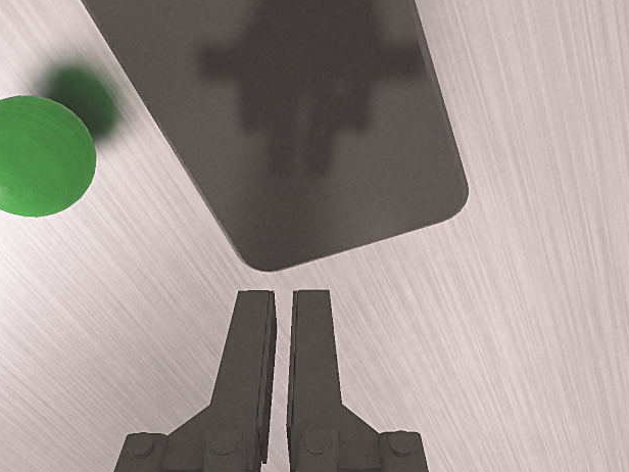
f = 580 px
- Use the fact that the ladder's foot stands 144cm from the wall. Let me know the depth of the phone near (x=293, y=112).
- 15.3cm
